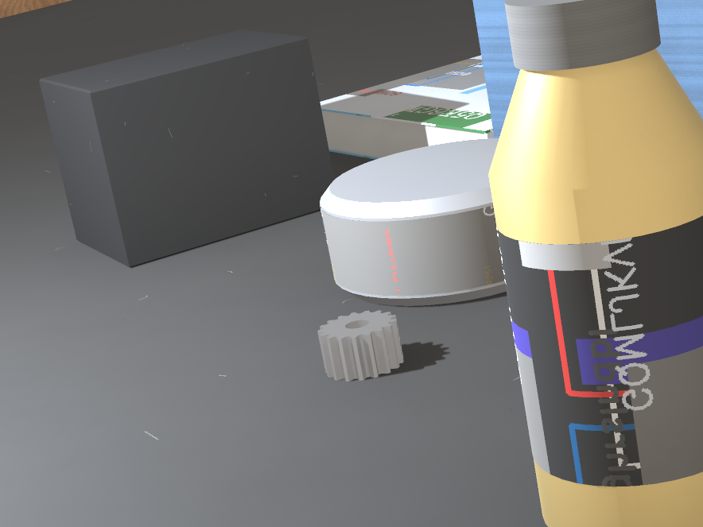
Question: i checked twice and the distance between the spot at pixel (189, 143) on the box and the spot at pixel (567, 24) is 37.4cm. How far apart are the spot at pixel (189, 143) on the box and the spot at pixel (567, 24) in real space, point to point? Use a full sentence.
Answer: A string stretched from the spot at pixel (189, 143) on the box to the spot at pixel (567, 24) would measure 37.4cm.

